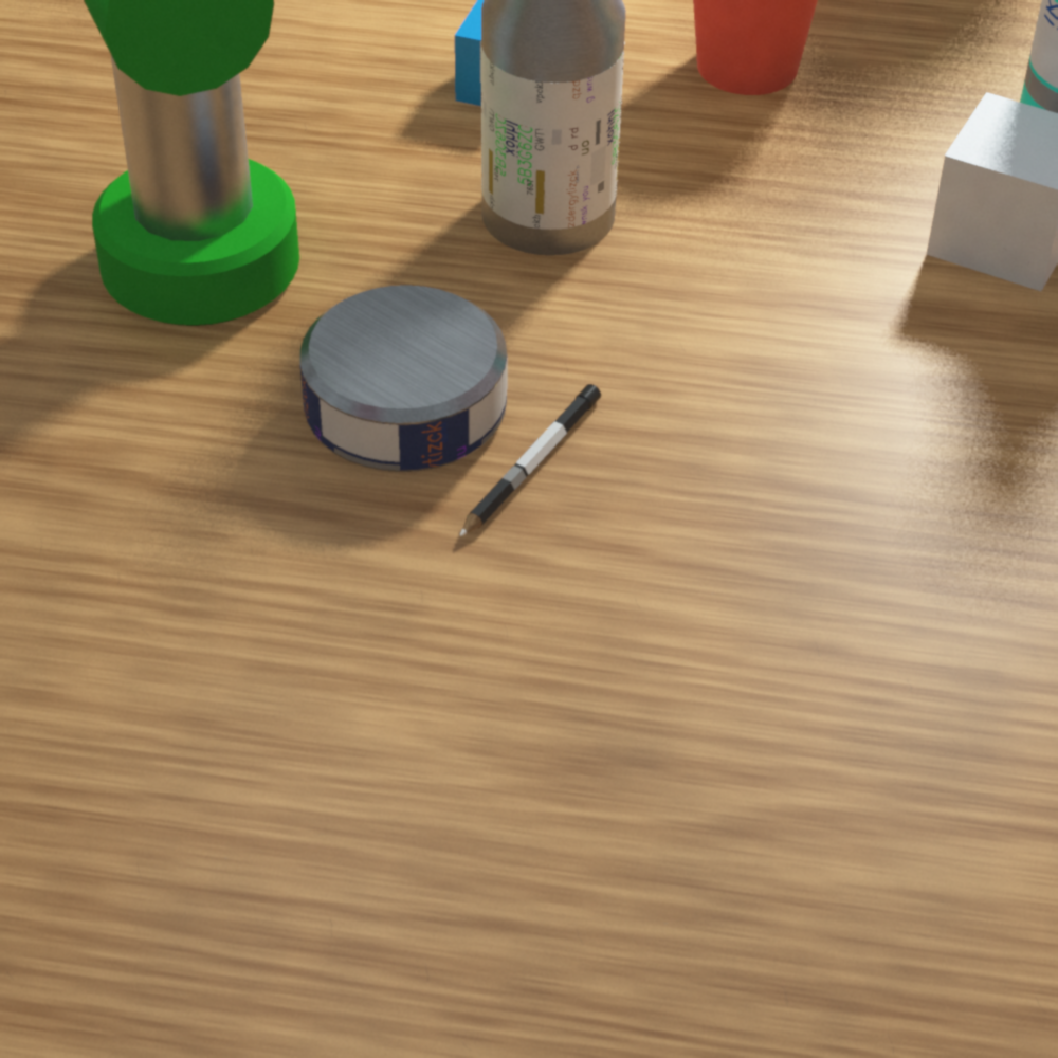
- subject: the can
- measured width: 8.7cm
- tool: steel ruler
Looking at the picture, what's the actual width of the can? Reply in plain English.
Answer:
8.7cm
